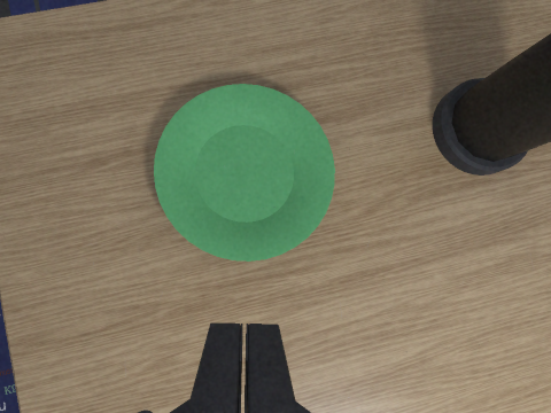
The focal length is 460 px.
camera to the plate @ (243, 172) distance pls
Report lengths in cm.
Estimated at 40.8 cm.

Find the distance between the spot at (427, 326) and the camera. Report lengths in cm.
I'd estimate 41.6 cm.

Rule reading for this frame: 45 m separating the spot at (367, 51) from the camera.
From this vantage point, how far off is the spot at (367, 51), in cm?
It looks closer to 45.1 cm, so I'd double-check that 45 m.

